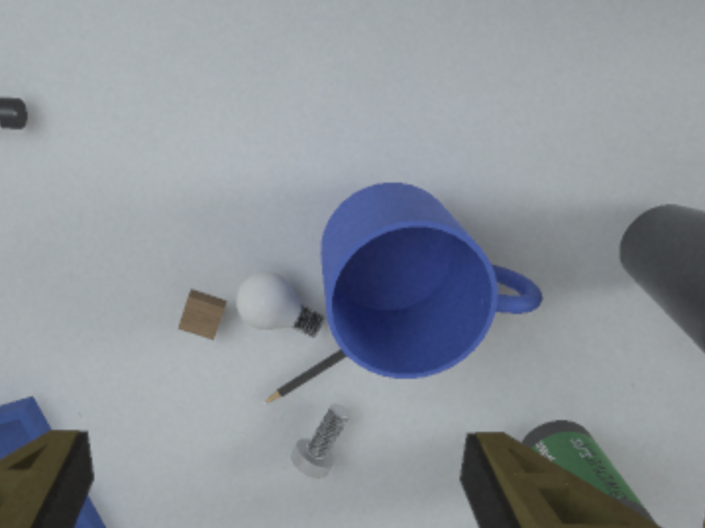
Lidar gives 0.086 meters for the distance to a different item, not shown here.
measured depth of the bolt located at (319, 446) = 0.435 meters
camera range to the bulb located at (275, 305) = 0.386 meters
